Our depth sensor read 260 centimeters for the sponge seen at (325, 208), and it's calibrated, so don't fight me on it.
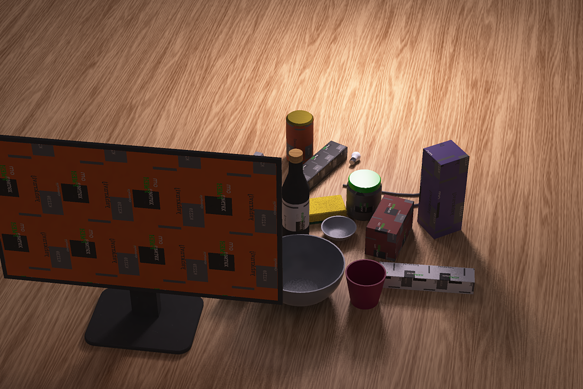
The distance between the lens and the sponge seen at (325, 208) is 260 centimeters.
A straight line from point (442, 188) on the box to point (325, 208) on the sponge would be 28 centimeters long.
